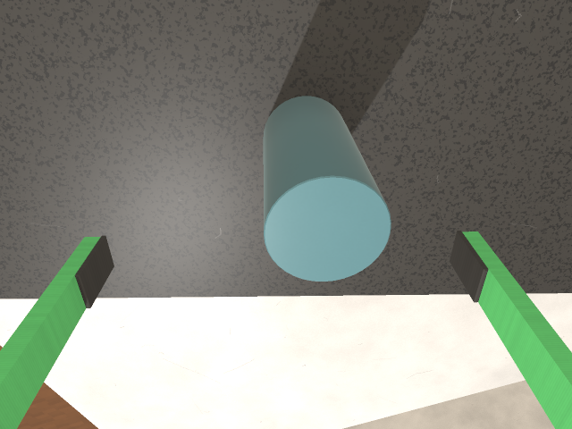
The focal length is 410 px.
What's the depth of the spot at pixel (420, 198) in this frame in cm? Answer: 23
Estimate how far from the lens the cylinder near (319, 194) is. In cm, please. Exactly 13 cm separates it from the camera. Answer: 13
